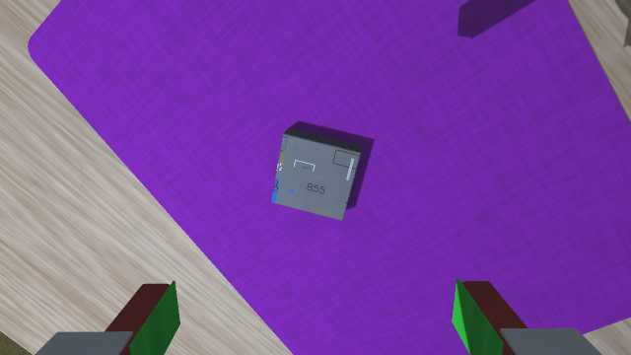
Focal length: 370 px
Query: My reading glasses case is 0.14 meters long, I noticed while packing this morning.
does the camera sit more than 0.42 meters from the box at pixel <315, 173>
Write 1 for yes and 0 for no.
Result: 0
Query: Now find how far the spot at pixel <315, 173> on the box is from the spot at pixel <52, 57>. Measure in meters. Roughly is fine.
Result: 0.28
